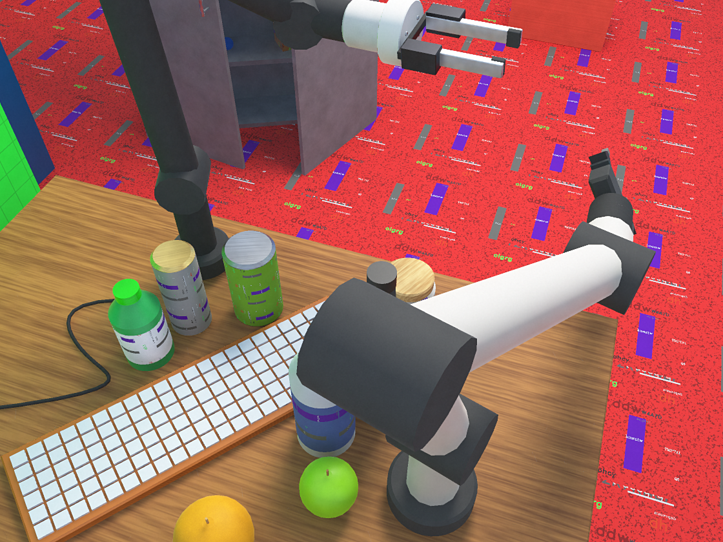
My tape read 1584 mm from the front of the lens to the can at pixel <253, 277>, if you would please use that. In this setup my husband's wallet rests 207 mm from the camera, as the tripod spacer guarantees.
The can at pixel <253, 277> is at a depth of 1584 mm.
